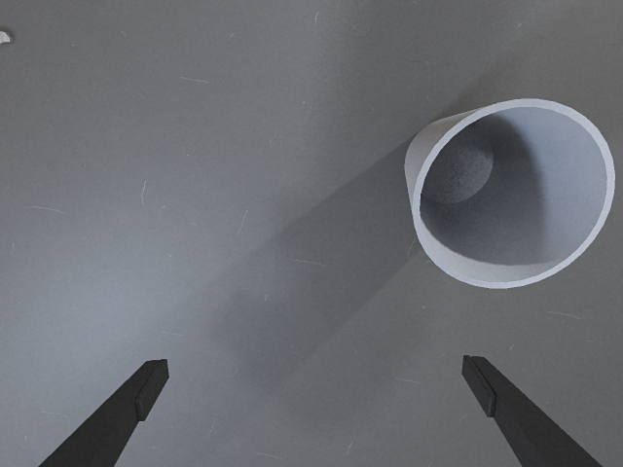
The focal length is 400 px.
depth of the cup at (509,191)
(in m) 0.228m
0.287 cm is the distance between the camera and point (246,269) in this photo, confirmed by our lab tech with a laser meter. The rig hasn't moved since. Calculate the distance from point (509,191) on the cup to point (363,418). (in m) 0.214m
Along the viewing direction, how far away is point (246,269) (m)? About 0.287m, going by the photo. Is 0.287 cm a typo?
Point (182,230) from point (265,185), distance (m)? 0.068m
